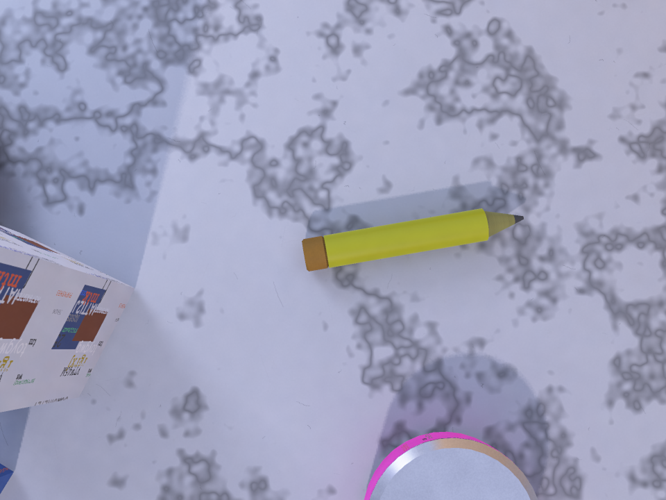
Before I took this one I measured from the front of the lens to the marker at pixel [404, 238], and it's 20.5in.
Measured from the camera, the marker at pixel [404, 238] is 20.5in away.
